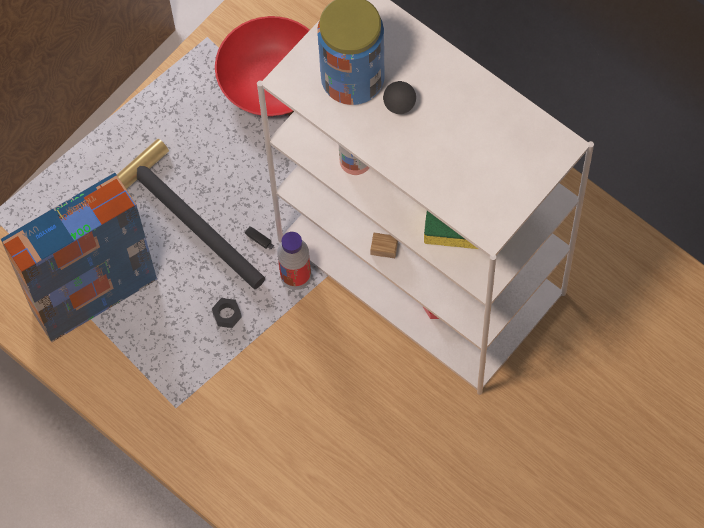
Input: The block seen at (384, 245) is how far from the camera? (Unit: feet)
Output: 10.3 feet
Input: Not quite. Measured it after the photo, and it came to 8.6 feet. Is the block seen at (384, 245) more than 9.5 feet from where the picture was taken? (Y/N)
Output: N
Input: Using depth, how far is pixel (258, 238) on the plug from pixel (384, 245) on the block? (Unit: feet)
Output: 0.8 feet
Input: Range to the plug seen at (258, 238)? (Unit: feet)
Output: 9.2 feet
